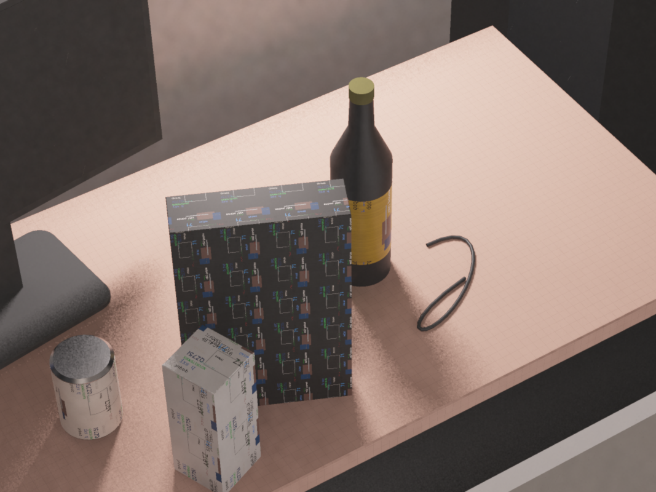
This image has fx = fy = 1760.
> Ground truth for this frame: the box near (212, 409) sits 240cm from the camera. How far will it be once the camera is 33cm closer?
207cm.
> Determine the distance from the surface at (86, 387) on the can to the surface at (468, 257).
69cm.
